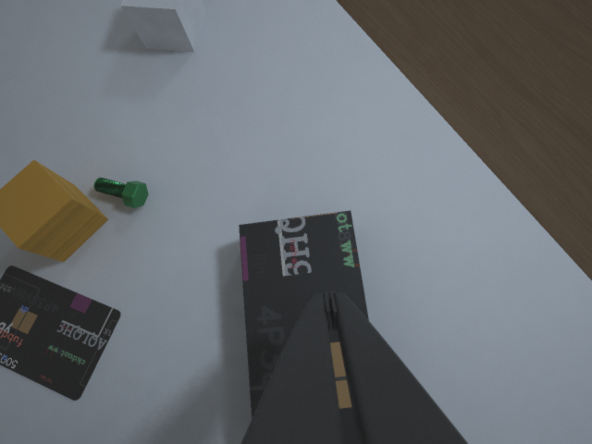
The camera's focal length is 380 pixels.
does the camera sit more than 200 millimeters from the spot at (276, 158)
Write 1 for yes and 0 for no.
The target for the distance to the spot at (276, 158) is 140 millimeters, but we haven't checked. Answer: 1
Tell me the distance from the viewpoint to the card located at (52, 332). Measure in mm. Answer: 230 millimeters
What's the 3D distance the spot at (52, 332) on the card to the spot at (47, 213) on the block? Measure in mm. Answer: 75 millimeters
